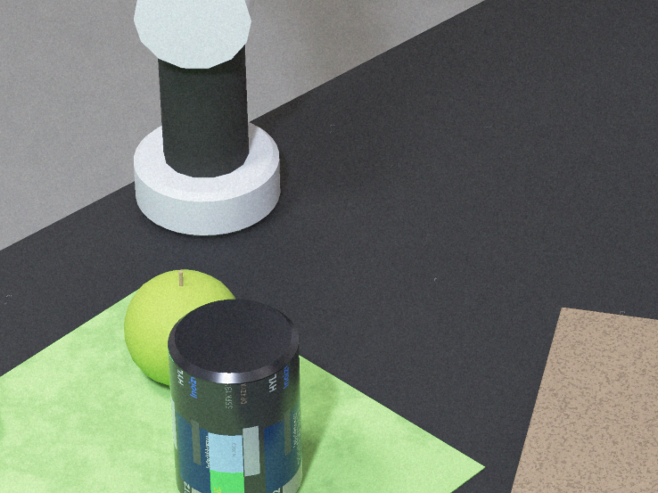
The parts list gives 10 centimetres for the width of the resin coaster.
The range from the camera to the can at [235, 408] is 171 centimetres.
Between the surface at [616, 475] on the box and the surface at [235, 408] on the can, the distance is 22 centimetres.
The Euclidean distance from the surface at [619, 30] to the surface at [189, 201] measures 38 centimetres.
